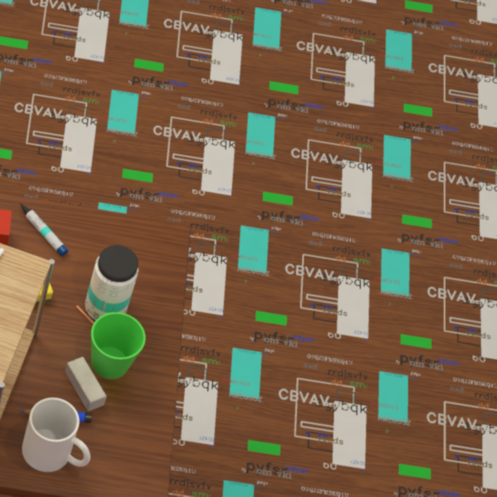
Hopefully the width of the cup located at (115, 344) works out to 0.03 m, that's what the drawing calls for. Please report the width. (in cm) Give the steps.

Distance from the camera ≈ 341.9 cm
Opposite edges: (91, 345), (143, 345)
Apparent size = 143 − 91 = 52 px
Focal length ≈ 2090 px
Physical size = distance from the camera × apparent size ÷ focal length = 341.9 × 52 ÷ 2090 = 8.5 cm
